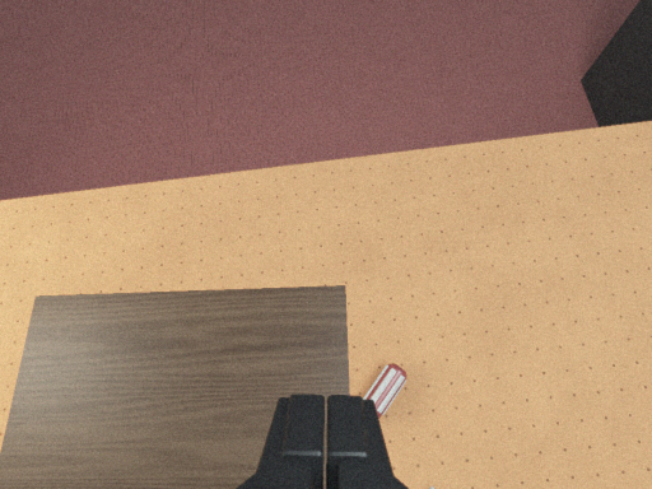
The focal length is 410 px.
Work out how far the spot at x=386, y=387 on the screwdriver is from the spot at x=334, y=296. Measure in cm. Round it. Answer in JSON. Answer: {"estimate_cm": 10}
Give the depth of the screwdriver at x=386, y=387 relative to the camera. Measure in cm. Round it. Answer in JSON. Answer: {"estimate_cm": 34}
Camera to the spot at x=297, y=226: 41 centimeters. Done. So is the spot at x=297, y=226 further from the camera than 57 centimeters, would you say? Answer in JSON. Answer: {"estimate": false}
